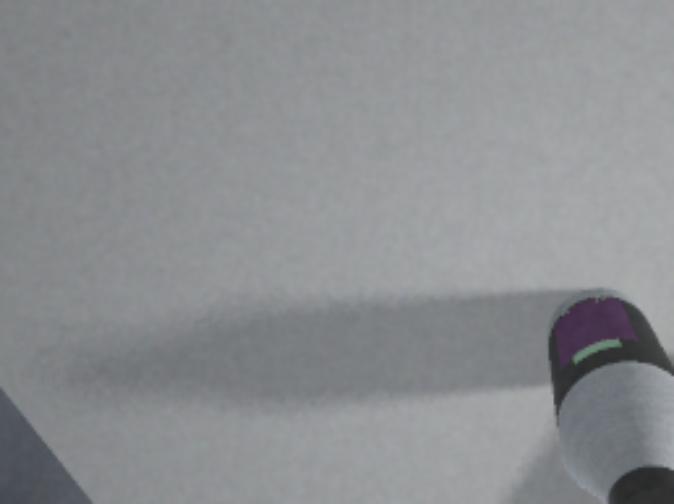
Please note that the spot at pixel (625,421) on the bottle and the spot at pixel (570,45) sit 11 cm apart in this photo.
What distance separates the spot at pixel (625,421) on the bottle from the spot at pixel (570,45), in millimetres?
110 mm
